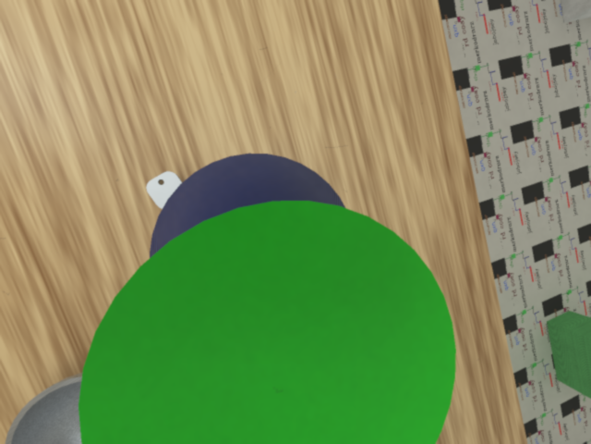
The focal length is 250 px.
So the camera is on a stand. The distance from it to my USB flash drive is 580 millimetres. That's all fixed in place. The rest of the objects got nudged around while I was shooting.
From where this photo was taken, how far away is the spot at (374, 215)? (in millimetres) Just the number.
209
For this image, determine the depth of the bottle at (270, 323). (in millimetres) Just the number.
19
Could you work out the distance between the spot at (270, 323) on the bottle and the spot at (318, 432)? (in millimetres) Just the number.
10
